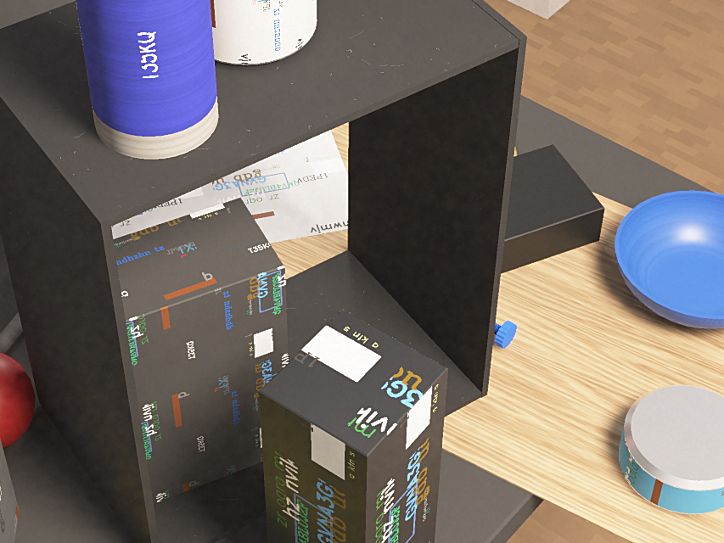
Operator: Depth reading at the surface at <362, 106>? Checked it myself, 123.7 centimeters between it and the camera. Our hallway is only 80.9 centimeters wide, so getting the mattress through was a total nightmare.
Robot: 123.7 centimeters
